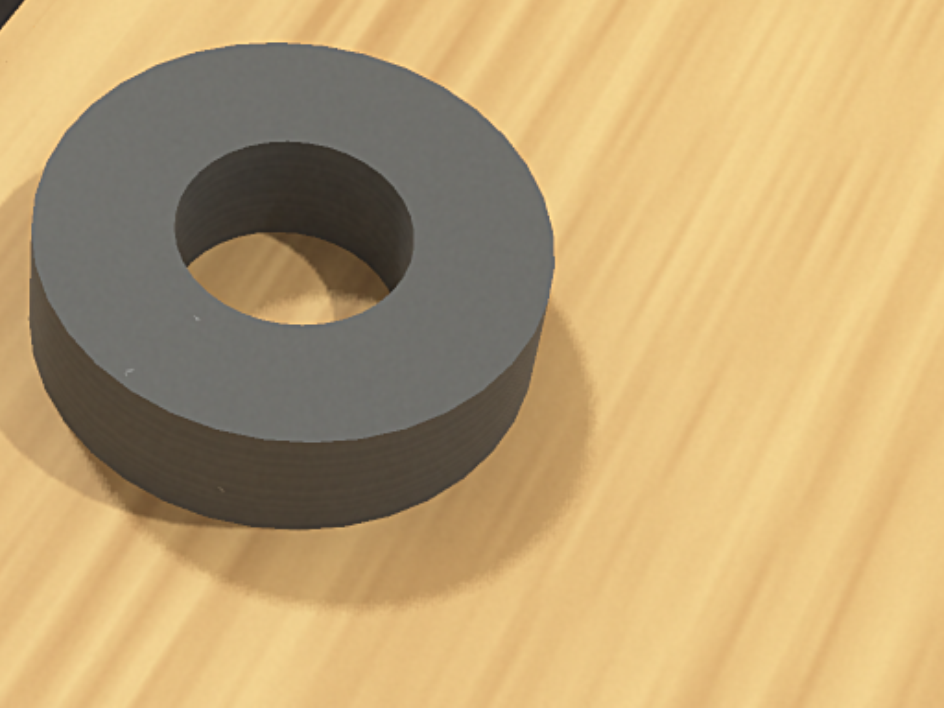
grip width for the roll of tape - 67 mm.
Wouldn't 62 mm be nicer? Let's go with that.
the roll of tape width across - 67 mm.
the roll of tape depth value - 378 mm.
